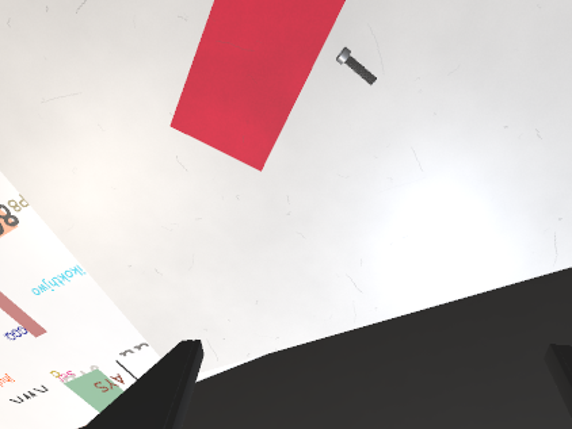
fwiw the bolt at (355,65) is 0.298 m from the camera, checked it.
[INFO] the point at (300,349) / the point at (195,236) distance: 0.872 m
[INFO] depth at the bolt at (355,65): 0.298 m
